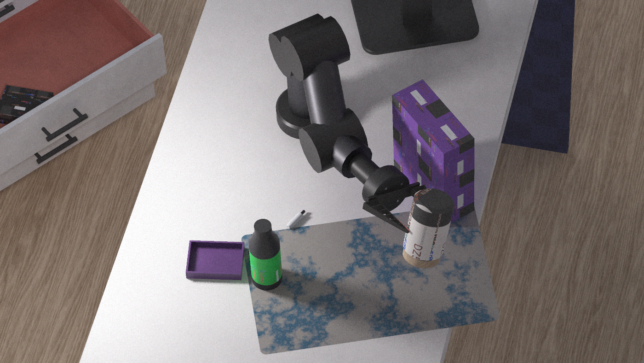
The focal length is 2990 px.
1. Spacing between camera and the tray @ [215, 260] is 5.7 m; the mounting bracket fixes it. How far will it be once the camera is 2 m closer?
3.7 m.
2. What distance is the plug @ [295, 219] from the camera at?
5.74 m.
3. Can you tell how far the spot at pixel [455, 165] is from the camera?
5.61 m.
